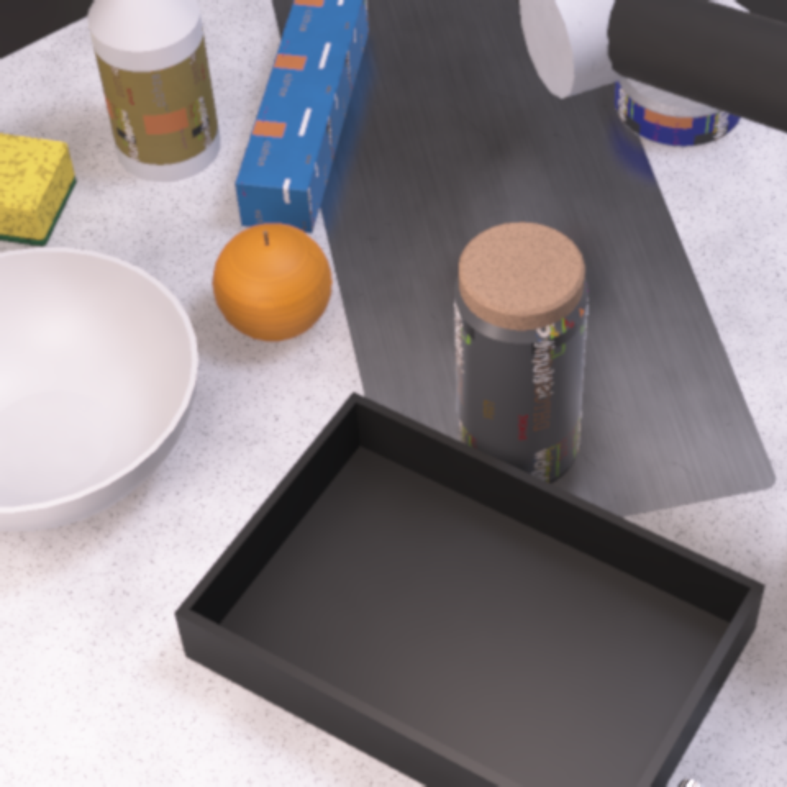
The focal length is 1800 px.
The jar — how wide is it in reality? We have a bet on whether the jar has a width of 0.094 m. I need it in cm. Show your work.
Depth: about 91.7 cm
Endpoints: (456, 353), (584, 353)
Size in pixels = 584 - 456 = 128 px
Physical size = depth * size in pixels / focal length = 91.7 * 128 / 1800 = 6.5 cm
